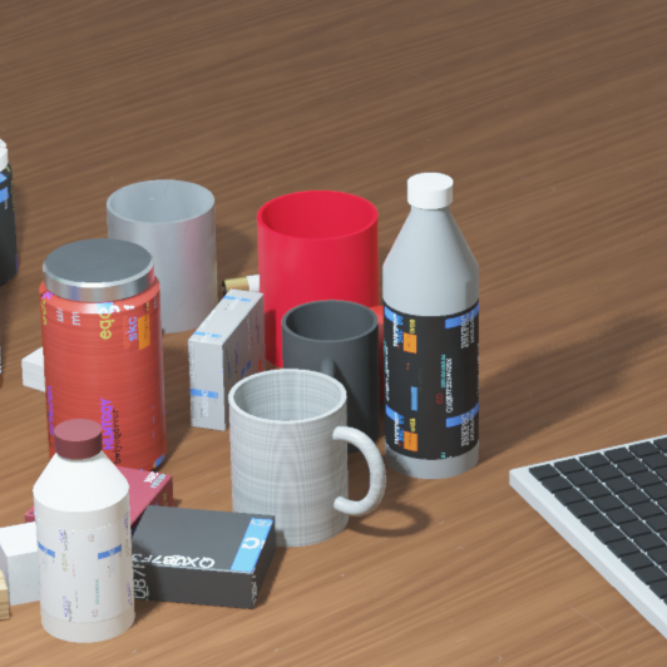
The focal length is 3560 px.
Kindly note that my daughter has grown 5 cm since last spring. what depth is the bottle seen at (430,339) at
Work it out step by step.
Real span ≈ 6.3 cm
Edges: (384, 325), (478, 325)
Apparent span = 478 - 384 = 94 px
Distance = focal length * real span / apparent span = 3560 * 6.3 / 94 = 238.6 cm
